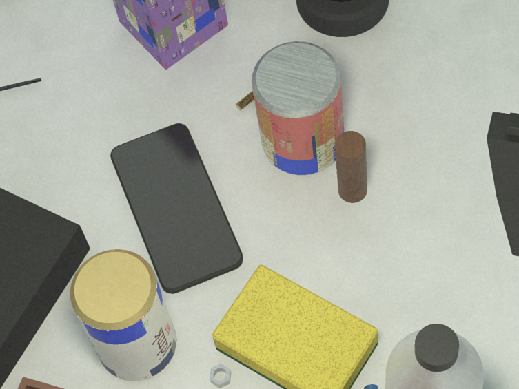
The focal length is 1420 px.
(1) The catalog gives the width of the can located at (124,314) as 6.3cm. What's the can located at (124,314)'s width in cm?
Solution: 6.3
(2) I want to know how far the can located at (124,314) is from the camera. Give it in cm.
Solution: 104.9
